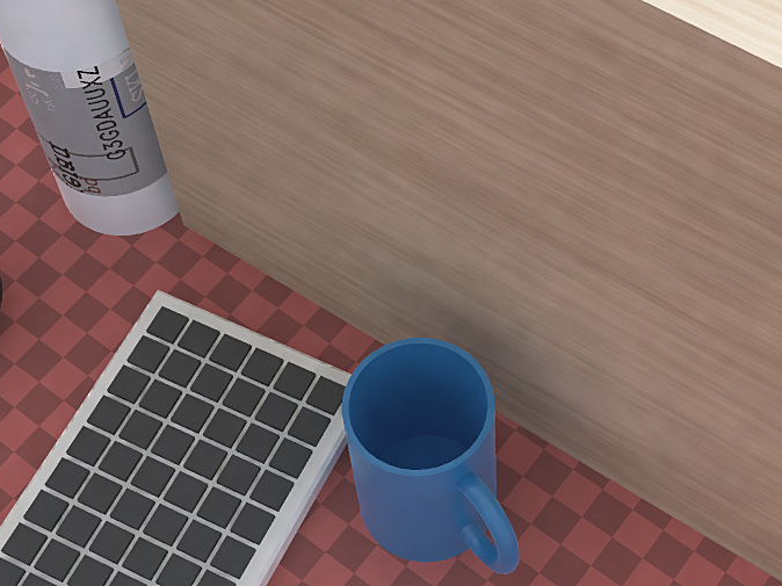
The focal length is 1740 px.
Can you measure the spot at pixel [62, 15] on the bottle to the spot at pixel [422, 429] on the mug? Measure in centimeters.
27.1 cm.
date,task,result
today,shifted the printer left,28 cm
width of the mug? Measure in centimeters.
6.6 cm.
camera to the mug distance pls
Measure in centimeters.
87.6 cm.
